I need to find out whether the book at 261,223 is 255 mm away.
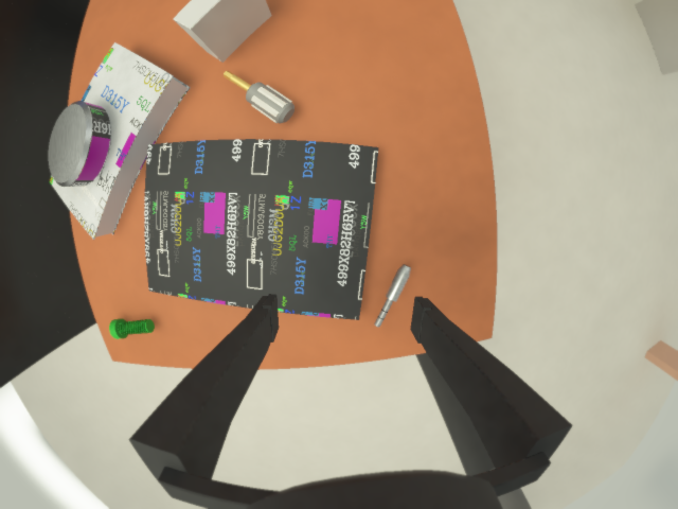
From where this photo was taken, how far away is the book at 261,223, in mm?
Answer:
Approx. 217 mm.
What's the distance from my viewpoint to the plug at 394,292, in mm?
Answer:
Approx. 230 mm.
